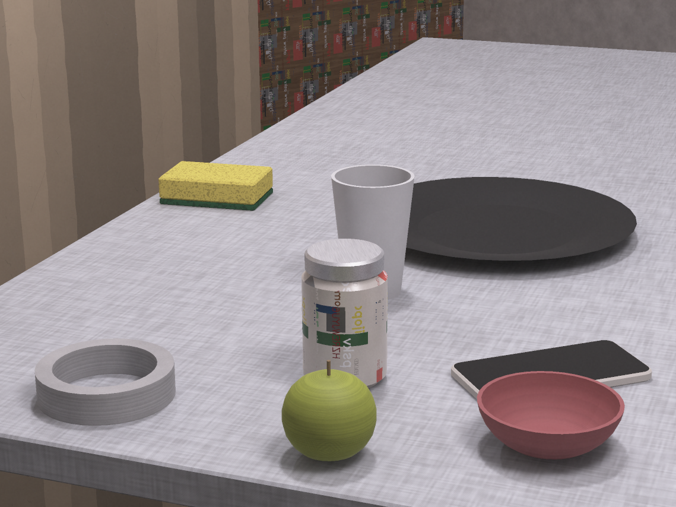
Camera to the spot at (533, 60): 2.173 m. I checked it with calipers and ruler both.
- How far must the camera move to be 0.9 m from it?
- 1.273 m.
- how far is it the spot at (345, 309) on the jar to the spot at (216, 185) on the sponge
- 0.481 m.
